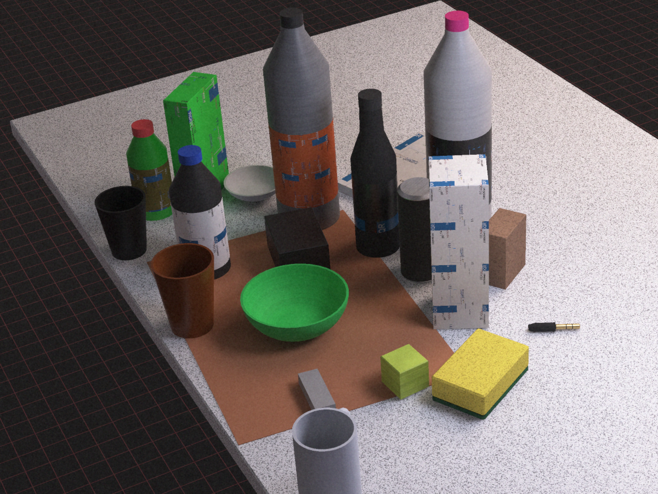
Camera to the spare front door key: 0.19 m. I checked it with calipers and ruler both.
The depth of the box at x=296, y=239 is 1.77 m.
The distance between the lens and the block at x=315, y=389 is 1.56 m.
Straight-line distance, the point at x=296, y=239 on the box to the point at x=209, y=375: 0.24 m.
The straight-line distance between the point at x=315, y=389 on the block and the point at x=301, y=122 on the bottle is 0.39 m.
